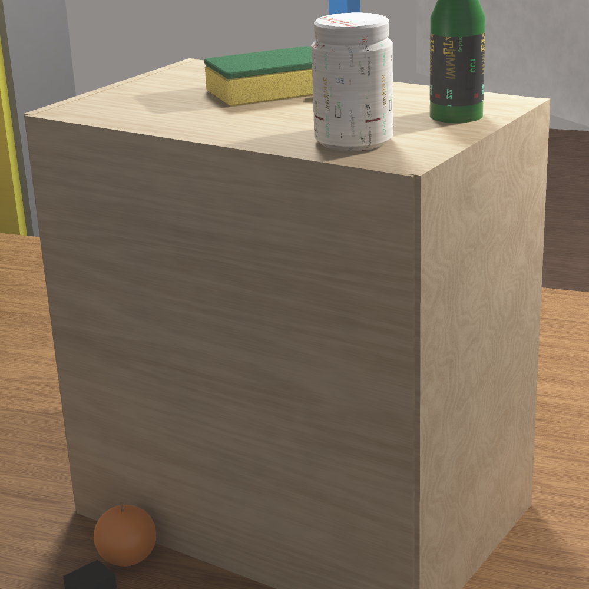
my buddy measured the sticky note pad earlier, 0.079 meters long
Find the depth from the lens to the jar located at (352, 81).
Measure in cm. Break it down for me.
True size: about 11.3 cm
Edges: (352, 13), (352, 151)
Apparent size = 151 - 13 = 138 px
Focal length: about 1220 px
Depth = focal length * true size / apparent size = 1220 * 11.3 / 138 = 99.9 cm
